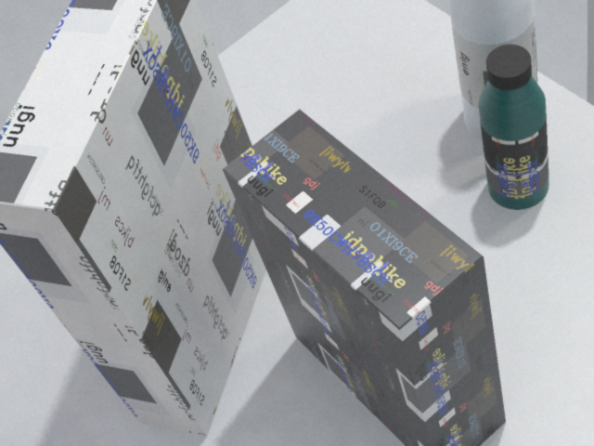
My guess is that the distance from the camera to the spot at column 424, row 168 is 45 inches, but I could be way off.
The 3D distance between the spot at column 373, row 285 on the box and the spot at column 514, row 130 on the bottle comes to 9.2 inches.
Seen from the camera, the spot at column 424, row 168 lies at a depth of 34.6 inches.
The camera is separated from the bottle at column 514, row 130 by 30 inches.
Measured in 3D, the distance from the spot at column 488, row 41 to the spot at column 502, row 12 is 1.1 inches.
